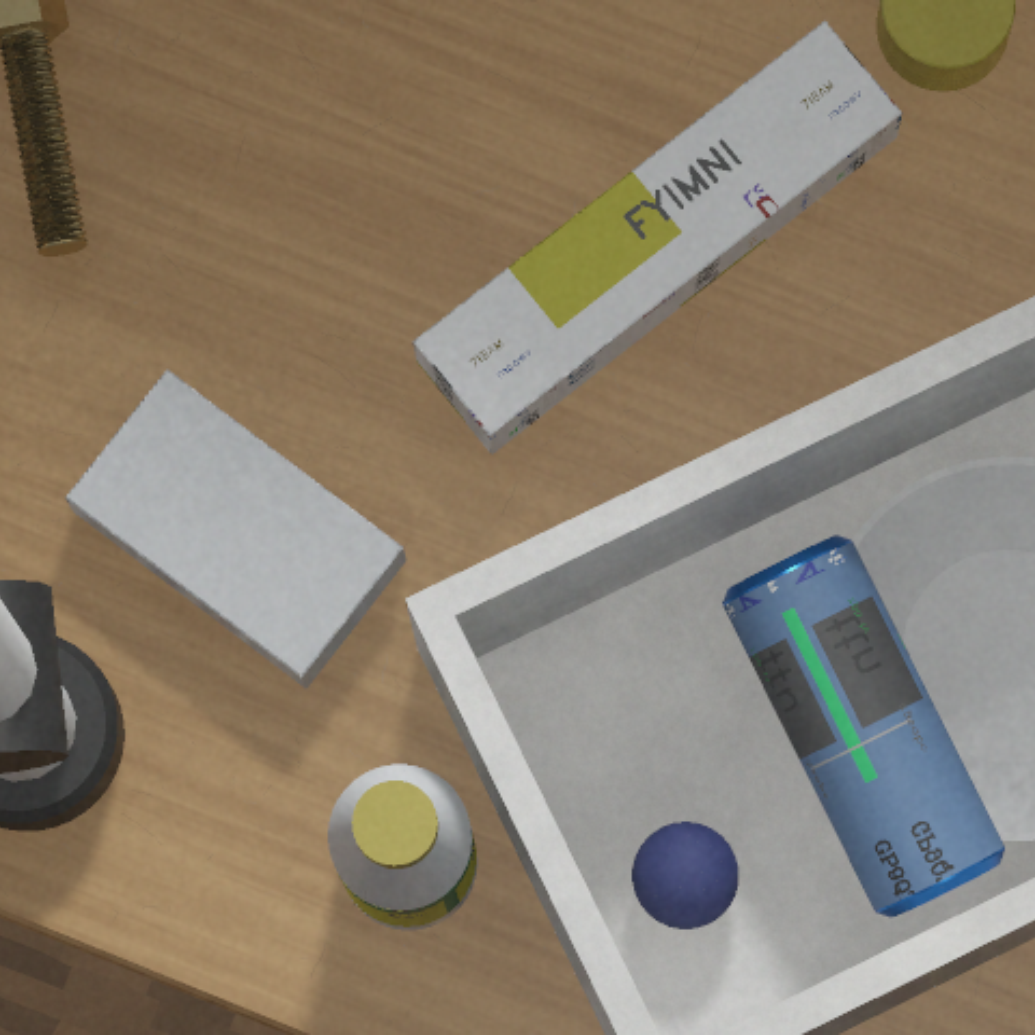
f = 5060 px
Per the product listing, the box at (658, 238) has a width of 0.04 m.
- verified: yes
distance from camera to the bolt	1.5 m
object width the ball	0.03 m
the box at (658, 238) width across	0.04 m
